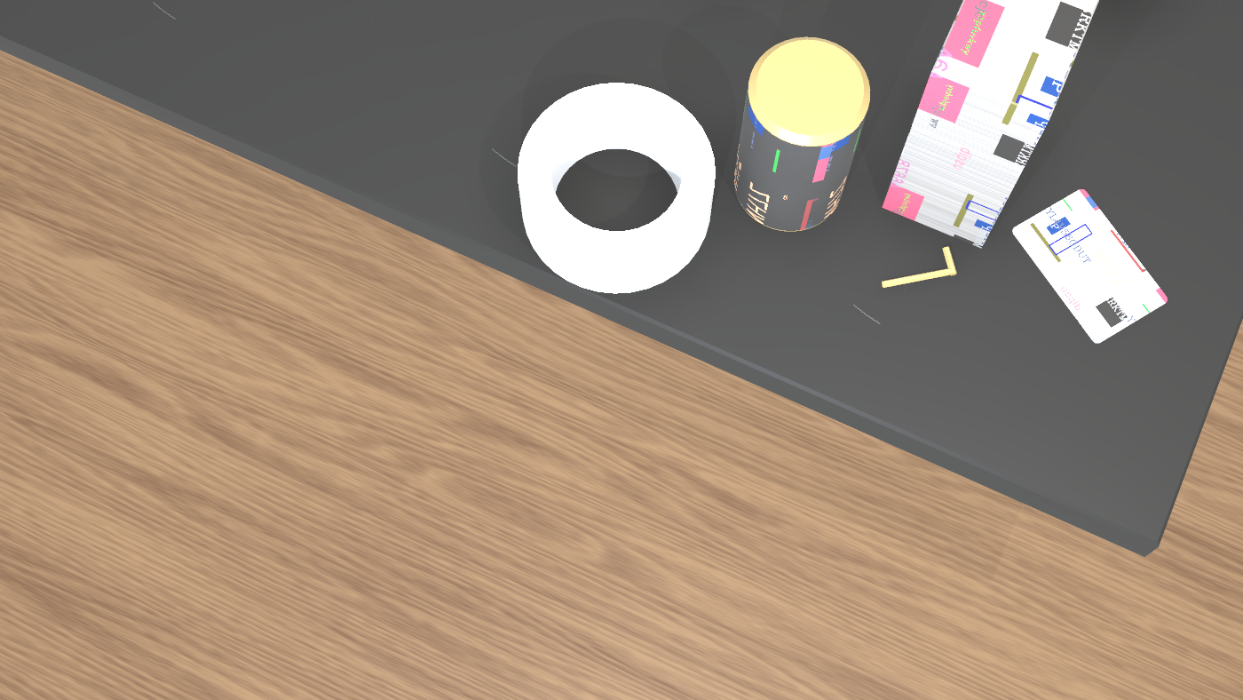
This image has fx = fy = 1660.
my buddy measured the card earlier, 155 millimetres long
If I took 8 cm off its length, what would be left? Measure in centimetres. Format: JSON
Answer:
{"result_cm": 7.5}
